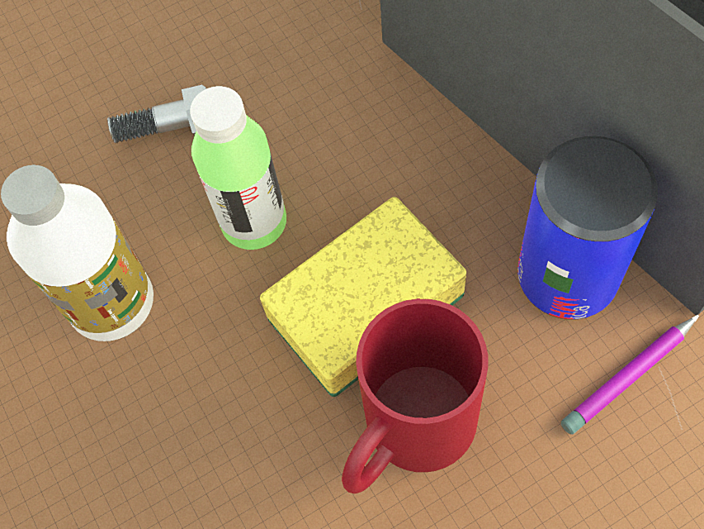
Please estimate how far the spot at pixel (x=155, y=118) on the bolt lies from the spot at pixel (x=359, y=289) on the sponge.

20.1 cm.

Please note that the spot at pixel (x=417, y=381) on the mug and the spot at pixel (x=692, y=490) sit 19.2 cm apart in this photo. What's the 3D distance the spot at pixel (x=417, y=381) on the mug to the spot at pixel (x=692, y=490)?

19.2 cm.

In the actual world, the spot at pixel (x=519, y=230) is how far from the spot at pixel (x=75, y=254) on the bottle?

31.7 cm.

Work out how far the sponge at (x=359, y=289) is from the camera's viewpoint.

67.1 cm.

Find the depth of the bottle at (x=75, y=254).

60.4 cm.

